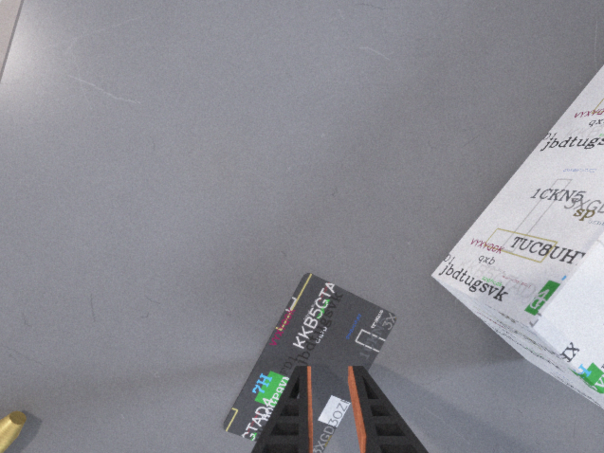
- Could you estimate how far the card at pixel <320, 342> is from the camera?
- 180 mm
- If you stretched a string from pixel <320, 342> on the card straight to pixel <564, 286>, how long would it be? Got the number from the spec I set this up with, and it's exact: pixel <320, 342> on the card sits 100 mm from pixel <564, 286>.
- 100 mm
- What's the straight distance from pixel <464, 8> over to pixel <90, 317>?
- 209 mm
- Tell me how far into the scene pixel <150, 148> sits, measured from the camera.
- 148 mm
